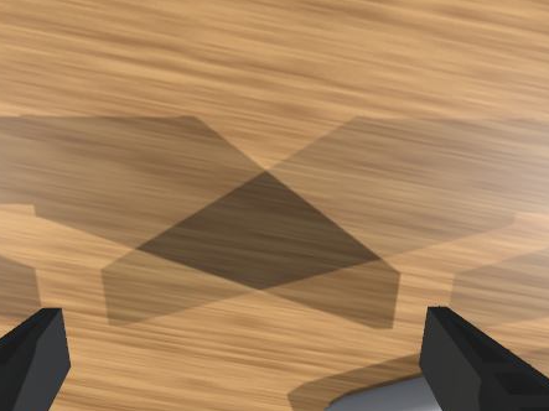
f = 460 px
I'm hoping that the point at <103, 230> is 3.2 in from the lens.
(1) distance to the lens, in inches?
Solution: 4.4 in
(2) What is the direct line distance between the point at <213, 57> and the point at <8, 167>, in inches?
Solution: 2.2 in
